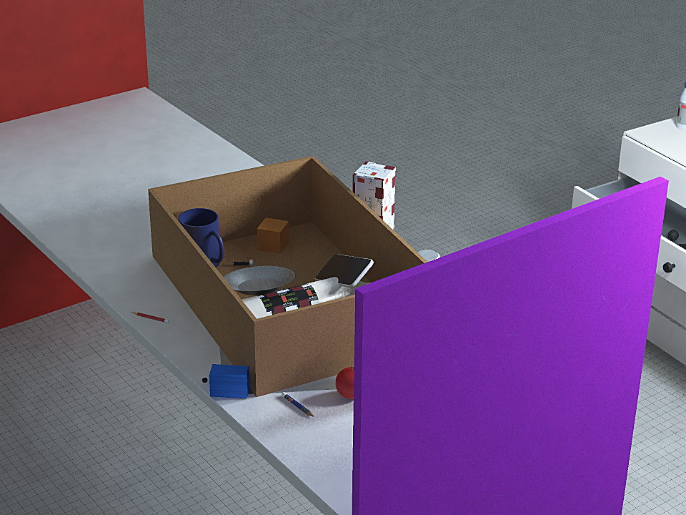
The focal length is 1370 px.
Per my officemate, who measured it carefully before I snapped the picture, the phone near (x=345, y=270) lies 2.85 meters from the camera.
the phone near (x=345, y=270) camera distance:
2.85 meters
